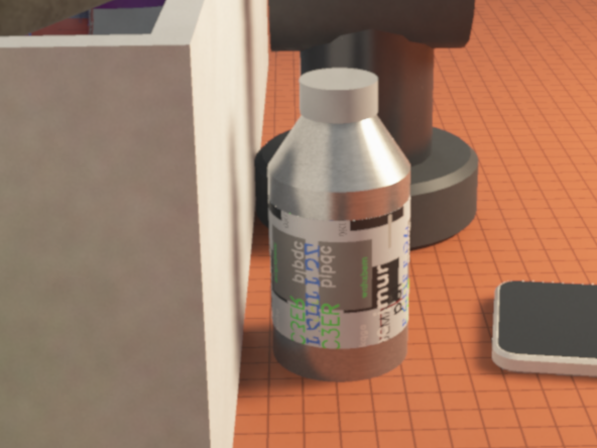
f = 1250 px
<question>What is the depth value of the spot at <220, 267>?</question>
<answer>16.1 inches.</answer>
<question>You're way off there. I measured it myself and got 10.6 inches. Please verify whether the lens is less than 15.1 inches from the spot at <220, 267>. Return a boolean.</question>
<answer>True</answer>
